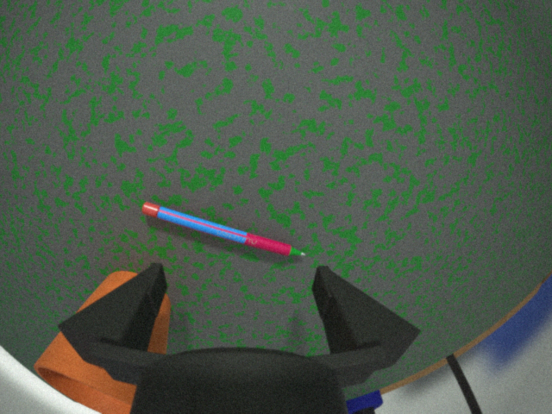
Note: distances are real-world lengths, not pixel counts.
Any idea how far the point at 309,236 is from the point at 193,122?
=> The vector from the point at 309,236 to the point at 193,122 has a length of 97 millimeters.
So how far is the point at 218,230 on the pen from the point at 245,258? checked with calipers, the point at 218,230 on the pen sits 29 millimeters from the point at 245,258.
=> The direct distance between the point at 218,230 on the pen and the point at 245,258 works out to 29 millimeters.
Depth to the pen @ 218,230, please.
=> The range from the camera to the pen @ 218,230 is 128 millimeters.
